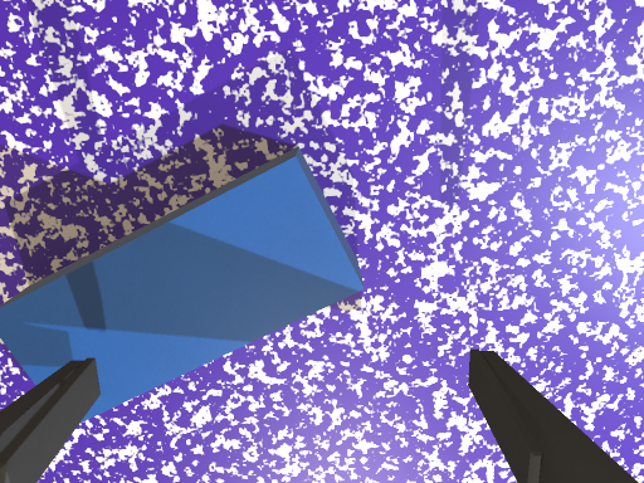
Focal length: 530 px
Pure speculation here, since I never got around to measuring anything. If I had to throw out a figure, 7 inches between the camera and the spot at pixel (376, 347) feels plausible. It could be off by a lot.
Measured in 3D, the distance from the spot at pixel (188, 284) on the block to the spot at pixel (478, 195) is 3 inches.
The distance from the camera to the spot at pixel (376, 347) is 6 inches.
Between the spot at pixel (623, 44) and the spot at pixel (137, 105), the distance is 5 inches.
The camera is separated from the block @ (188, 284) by 5 inches.
